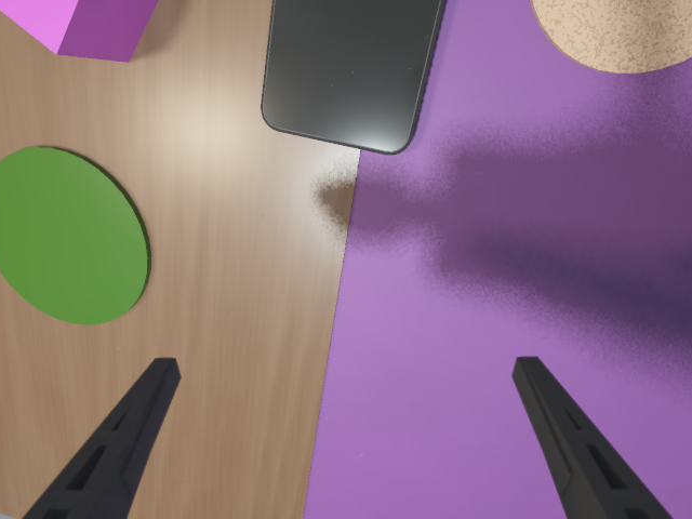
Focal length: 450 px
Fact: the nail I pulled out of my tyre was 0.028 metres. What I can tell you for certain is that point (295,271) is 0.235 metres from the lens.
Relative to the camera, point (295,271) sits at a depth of 0.235 metres.
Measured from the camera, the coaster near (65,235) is 0.248 metres away.
